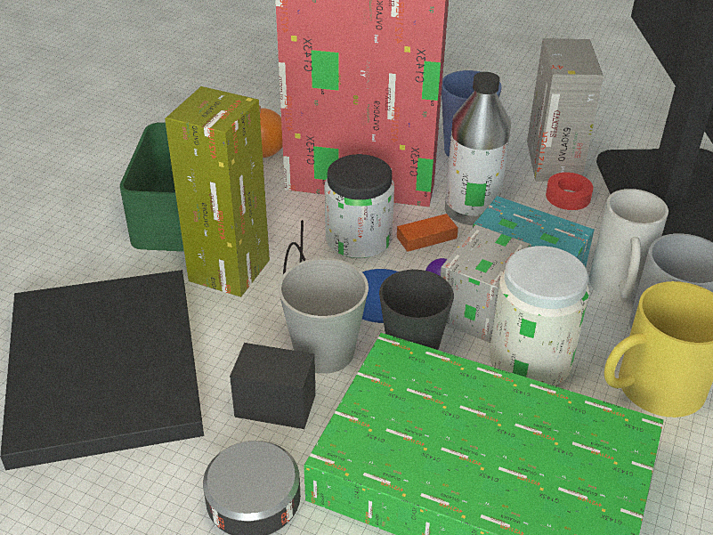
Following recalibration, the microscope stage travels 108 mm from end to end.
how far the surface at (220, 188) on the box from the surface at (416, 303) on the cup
238 mm
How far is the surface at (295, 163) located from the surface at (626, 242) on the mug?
423 mm
